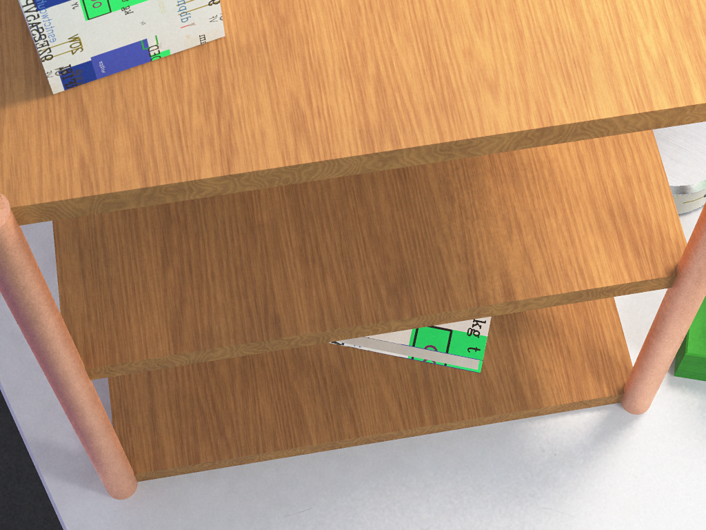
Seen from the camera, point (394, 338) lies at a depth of 0.866 m.
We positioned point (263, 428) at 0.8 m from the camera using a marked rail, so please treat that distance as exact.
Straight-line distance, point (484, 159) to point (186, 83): 0.204 m.
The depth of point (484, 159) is 0.698 m.
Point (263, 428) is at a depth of 0.8 m.
